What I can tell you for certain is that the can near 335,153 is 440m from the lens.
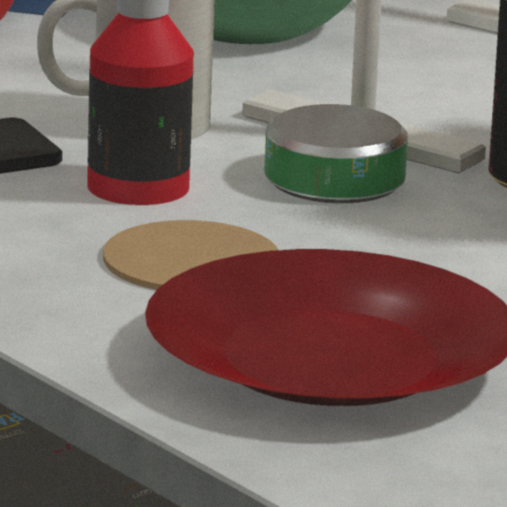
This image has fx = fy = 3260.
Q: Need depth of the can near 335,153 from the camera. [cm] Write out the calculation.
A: 440m can't be right, so I'll go by the picture.
Actual size ≈ 8.4 cm
Endpoints: (264, 150), (405, 156)
Apparent size = √((405 - 264)² + (156 - 150)²) = 141 px
Depth = focal length · actual size / apparent size = 3260 · 8.4 / 141 = 194.2 cm
